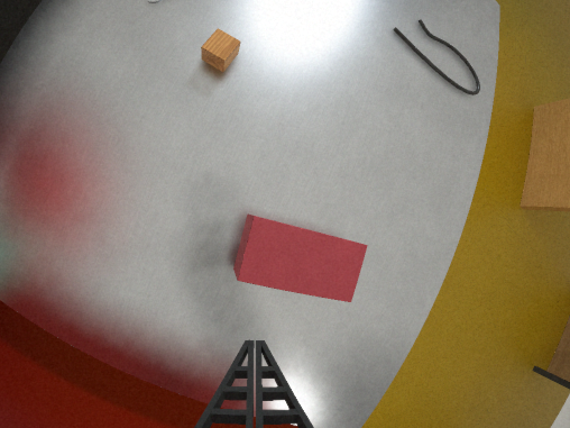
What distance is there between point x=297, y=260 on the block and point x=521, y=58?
211.9 cm.
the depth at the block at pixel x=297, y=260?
27.8 cm.
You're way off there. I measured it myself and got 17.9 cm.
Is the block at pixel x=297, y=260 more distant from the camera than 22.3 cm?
Nope.
